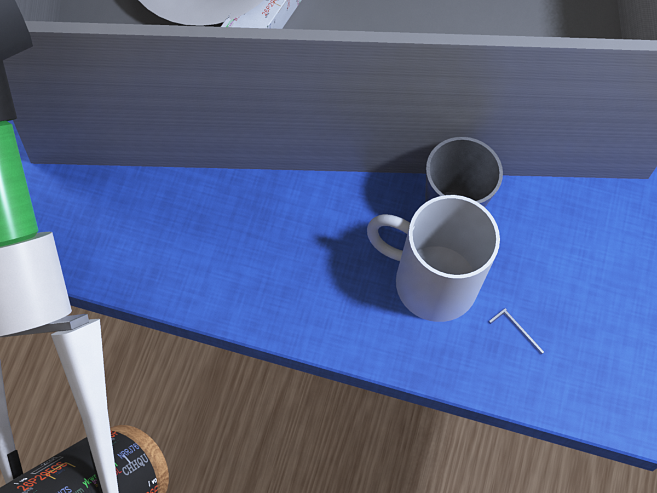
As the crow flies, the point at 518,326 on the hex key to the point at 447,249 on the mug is 0.098 m.
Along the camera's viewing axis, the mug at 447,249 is 1.041 m out.
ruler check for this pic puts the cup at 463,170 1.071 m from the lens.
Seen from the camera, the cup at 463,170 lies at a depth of 1.071 m.
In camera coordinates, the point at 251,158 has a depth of 1.09 m.
